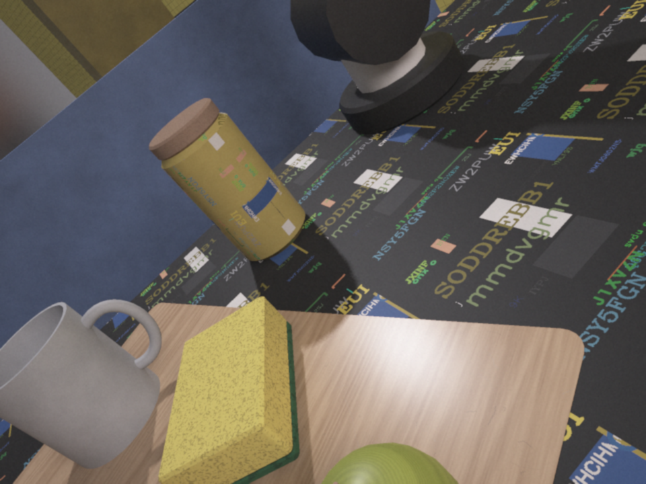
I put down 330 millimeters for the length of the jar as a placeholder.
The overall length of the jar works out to 149 millimeters.
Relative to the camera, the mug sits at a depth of 366 millimeters.
